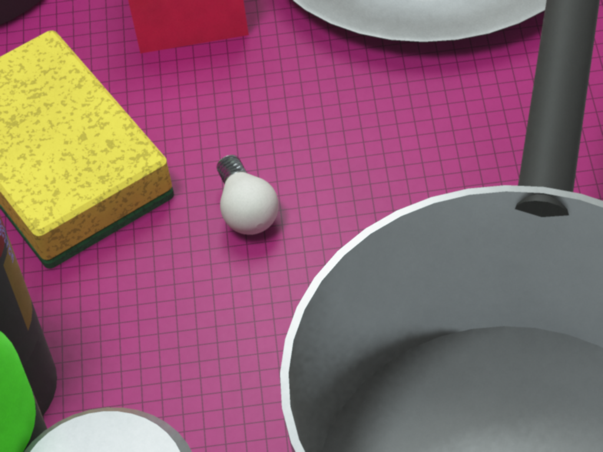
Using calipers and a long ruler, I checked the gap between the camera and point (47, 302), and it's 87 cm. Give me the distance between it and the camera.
87 cm
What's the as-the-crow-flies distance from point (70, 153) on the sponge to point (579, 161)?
around 26.5 cm
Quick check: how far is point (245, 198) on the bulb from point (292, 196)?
around 4.2 cm
